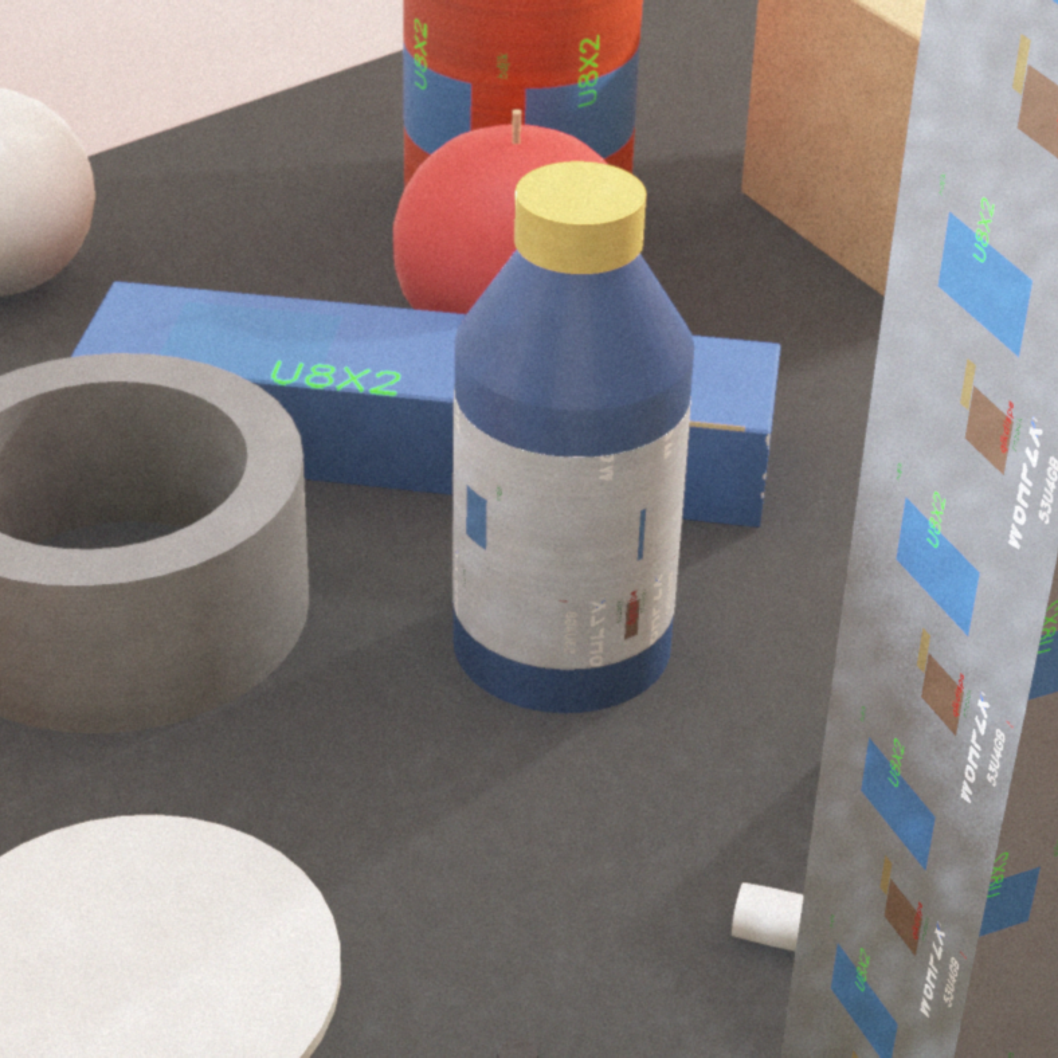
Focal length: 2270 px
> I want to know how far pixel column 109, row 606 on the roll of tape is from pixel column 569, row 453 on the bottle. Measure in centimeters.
11.9
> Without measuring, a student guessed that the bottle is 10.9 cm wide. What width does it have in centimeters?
5.6
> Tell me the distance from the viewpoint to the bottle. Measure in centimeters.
53.5
